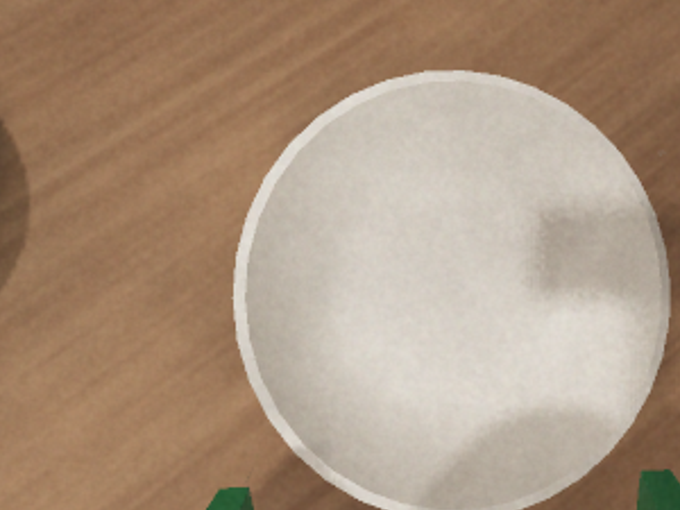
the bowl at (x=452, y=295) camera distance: 19.7 cm
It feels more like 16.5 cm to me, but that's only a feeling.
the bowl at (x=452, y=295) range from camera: 19.7 cm
